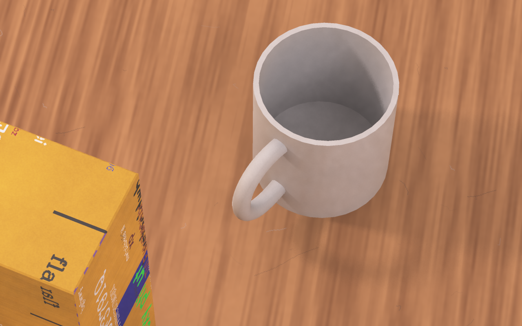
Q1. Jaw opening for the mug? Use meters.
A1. Around 0.077 meters, I'd say.

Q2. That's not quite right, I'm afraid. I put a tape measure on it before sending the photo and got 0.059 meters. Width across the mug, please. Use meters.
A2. 0.059 meters, going by the figure you gave.

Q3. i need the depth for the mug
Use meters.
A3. The depth is 0.753 meters.

